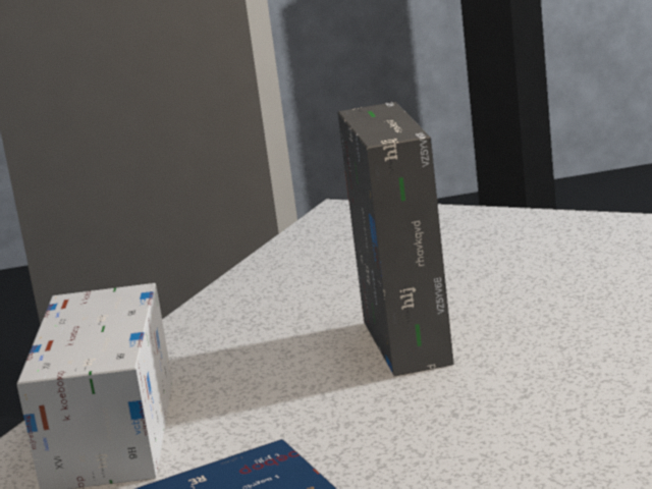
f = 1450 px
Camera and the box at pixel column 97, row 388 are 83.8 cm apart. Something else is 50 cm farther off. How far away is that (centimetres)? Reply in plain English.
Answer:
Going by the figure you gave, it's 133.8 cm.
